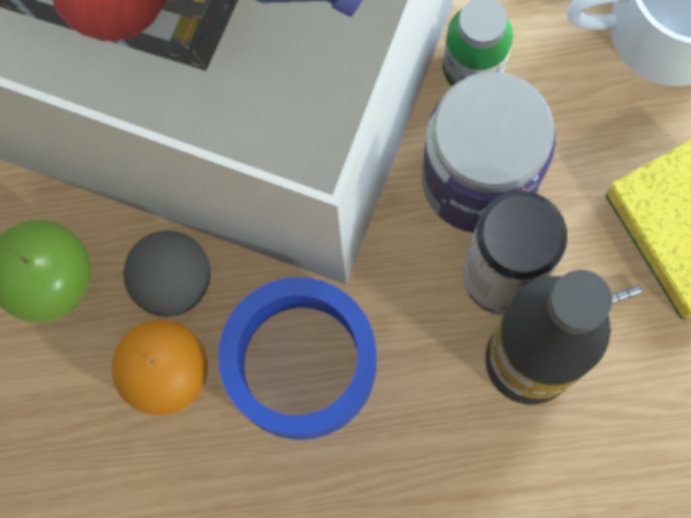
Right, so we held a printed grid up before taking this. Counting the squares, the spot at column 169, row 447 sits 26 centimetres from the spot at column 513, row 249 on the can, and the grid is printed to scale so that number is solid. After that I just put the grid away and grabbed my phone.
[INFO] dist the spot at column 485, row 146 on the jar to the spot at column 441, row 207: 8 centimetres
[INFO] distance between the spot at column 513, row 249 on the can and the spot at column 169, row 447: 26 centimetres
